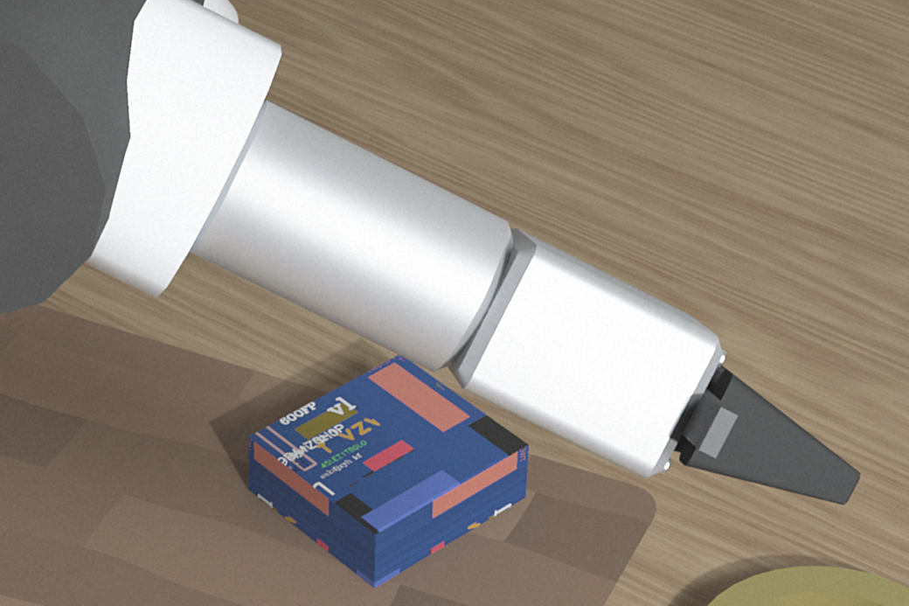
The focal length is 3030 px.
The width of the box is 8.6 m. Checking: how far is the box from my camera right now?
about 115.8 centimeters
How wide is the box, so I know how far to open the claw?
Roughly 8.6 centimeters. The 8.6 m figure must have the wrong number or unit.
